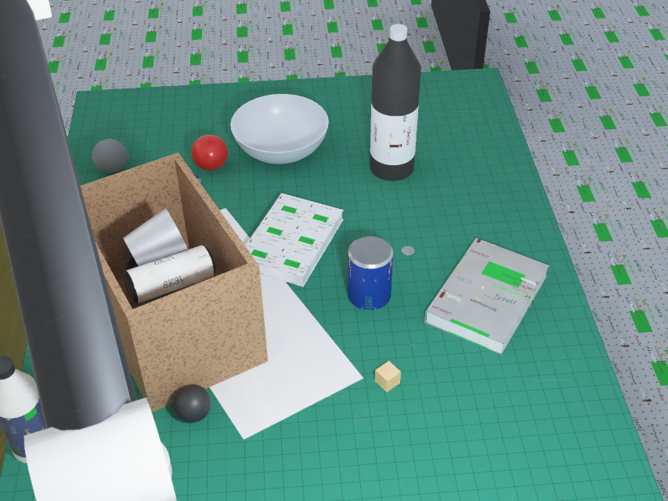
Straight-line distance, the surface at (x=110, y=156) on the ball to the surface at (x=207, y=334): 0.57 meters.
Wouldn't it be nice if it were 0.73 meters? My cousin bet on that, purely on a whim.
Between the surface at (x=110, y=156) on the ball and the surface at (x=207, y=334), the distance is 0.57 meters.
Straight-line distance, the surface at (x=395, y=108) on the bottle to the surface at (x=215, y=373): 0.59 meters.
